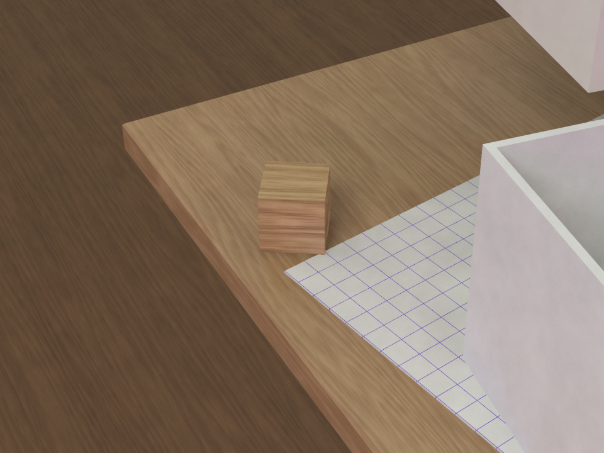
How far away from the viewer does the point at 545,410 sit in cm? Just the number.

68.8

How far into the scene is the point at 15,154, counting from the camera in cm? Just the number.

220.8

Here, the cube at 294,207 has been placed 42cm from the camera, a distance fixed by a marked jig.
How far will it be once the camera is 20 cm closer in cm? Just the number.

22

